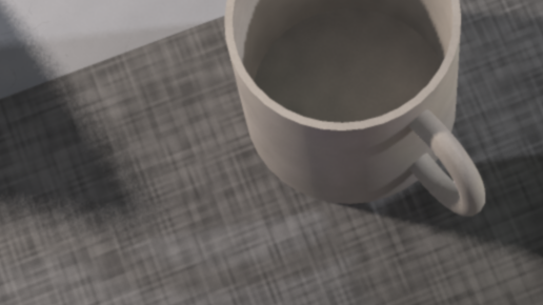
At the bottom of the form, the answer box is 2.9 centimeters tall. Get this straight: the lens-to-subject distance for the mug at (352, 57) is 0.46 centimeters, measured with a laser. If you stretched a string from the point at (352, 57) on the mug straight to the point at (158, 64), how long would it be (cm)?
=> 8.3 centimeters
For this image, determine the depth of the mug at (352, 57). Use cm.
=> I think there's been a mix-up: it looks like 82 centimeters, not 0.46 centimeters.
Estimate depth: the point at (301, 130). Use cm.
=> 72.5 centimeters
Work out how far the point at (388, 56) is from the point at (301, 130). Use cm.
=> 10.7 centimeters
